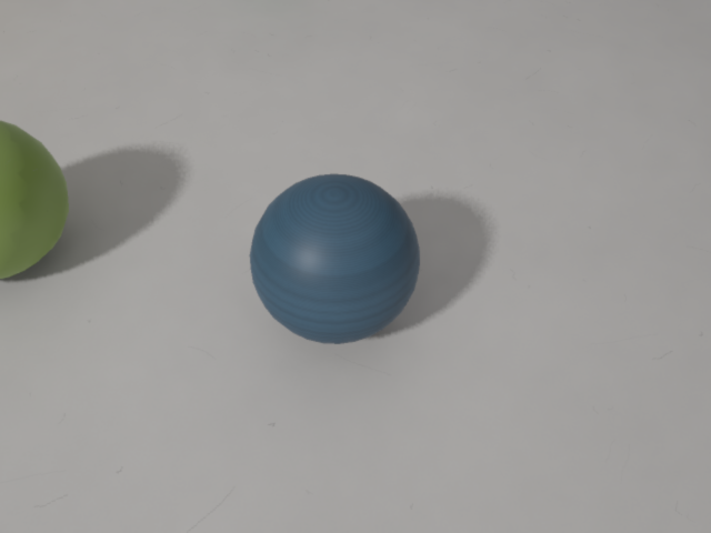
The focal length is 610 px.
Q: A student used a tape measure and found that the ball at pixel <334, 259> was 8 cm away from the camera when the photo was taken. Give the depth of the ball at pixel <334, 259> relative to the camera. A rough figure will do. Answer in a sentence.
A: That's 8 cm.
